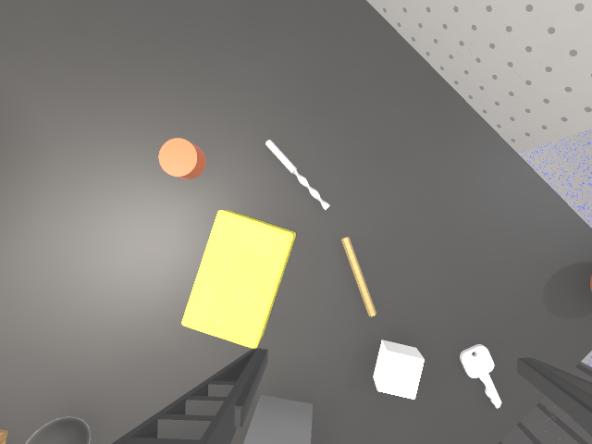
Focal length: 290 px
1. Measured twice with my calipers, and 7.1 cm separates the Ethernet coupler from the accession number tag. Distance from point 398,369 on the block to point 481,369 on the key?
7.5 cm.
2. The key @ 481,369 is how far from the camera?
21.9 cm.
